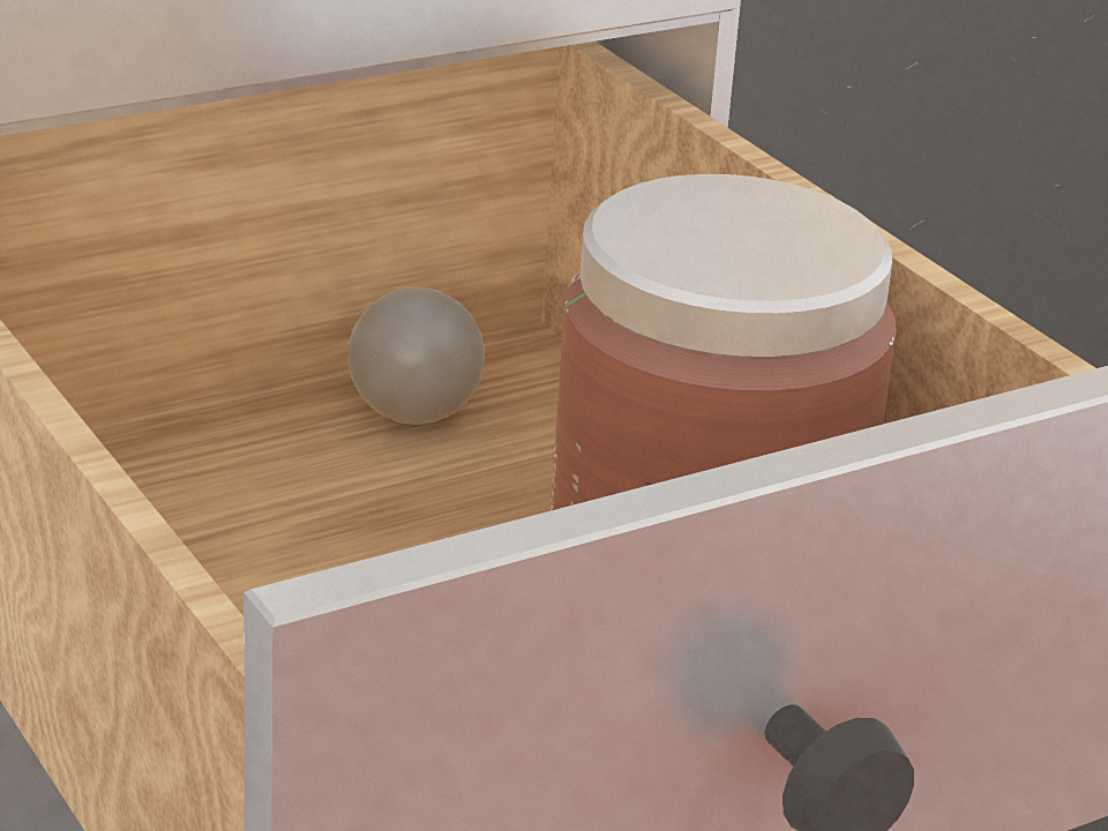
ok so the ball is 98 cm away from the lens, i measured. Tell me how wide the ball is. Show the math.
Depth = 98.0 cm (your figure)
Opposite edges: (349, 356), (484, 356)
Size in the image = 484 - 349 = 135 px
Focal length: about 2490 px
Physical size = depth * size in the image / focal length = 98.0 * 135 / 2490 = 5.3 cm
